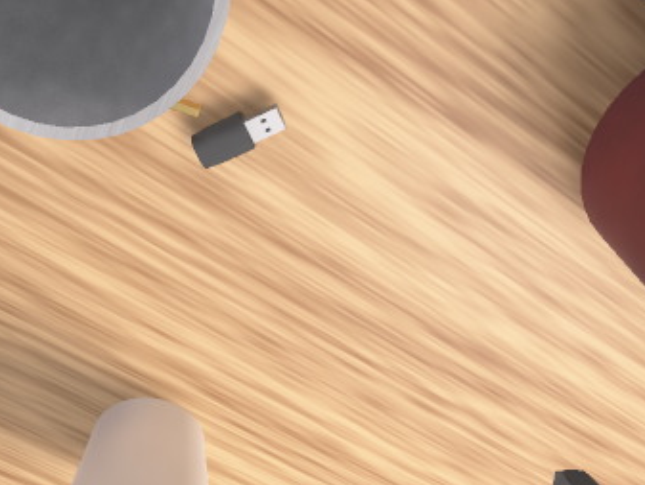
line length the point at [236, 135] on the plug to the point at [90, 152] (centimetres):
5.4
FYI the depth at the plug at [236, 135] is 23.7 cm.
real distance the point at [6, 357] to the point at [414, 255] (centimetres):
17.4
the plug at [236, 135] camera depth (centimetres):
23.7
